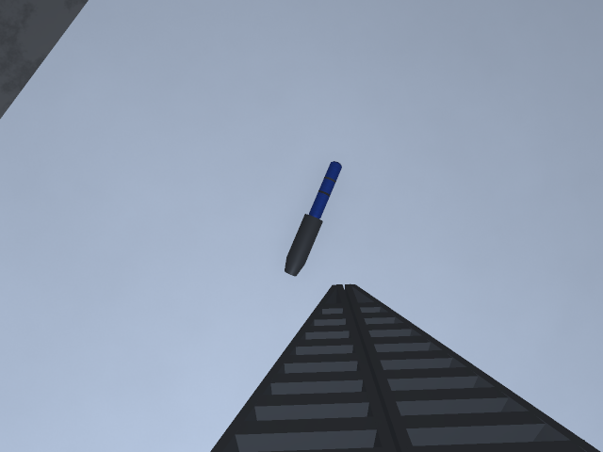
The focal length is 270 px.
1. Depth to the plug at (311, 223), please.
About 5 in.
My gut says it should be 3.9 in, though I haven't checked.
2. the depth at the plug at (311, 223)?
About 5 in.
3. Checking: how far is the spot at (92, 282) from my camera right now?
About 5.1 in.
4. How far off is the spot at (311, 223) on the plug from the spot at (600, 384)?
About 7.3 in.
